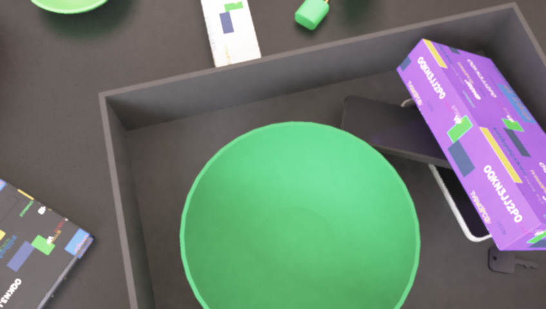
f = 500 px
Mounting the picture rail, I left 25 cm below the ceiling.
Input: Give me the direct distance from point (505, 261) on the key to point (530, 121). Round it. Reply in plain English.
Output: I get 13 cm.
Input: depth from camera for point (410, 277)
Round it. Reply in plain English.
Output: It's roughly 38 cm from the lens.
